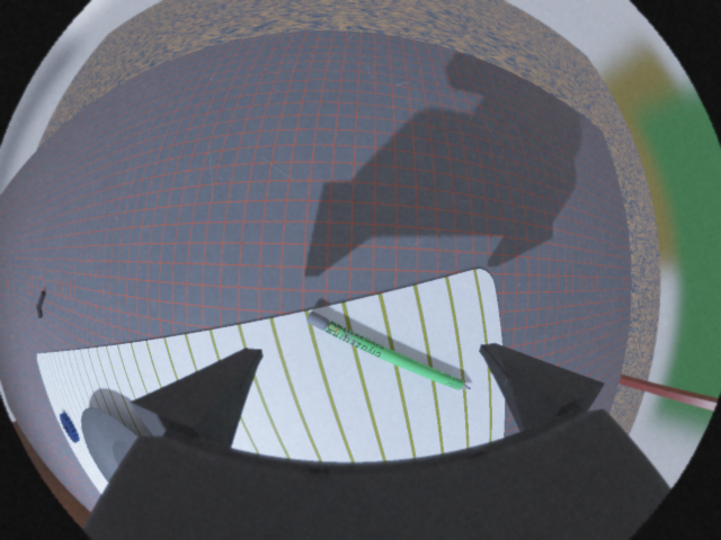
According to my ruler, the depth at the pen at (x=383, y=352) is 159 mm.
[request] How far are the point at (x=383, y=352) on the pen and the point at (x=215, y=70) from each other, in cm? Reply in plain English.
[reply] Straight line: 34.6 cm.
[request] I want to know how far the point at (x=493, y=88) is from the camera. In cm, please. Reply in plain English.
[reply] 20 cm.
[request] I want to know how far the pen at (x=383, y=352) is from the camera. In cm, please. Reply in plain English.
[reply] 15.9 cm from the camera.
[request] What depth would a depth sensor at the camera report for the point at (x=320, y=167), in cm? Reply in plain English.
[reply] The camera is 17.3 cm from the point at (x=320, y=167).
